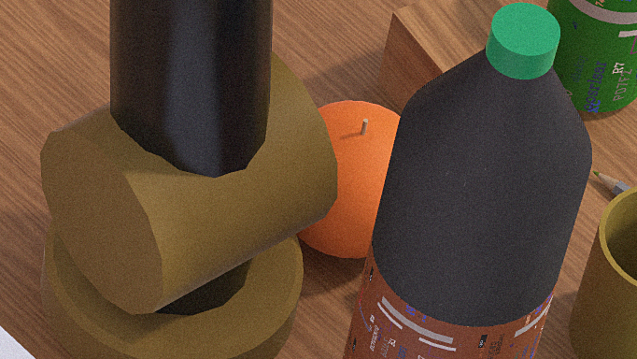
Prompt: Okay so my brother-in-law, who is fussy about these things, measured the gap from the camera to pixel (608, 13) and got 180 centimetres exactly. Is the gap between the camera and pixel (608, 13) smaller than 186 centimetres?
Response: yes

